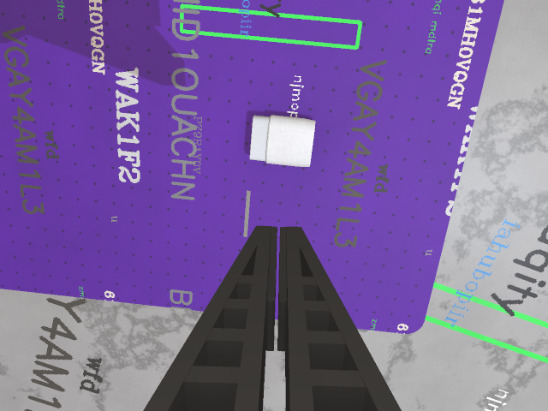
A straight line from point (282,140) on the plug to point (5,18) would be 15.9 centimeters long.
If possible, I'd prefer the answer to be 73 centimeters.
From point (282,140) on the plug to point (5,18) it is 15.9 centimeters.
